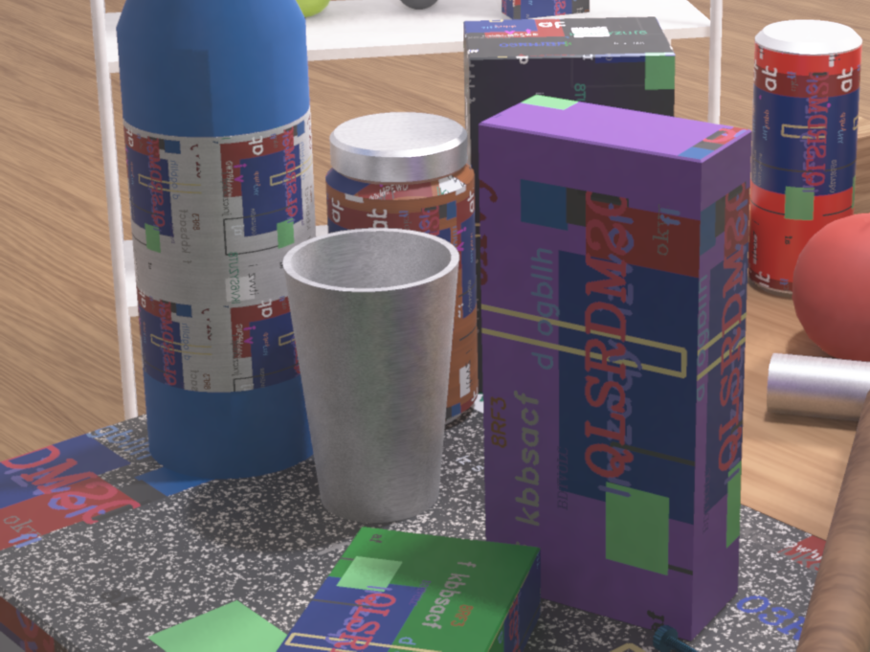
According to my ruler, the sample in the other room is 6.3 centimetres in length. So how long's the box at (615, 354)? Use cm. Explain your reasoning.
Depth ≈ 74.4 cm
Edges: (600, 615), (616, 109)
Size in pixels = sqrt((616 - 600)^2 + (615 - 109)^2) = 506 px
Focal length ≈ 2070 px
True size = depth * size in pixels / focal length = 74.4 * 506 / 2070 = 18.2 cm
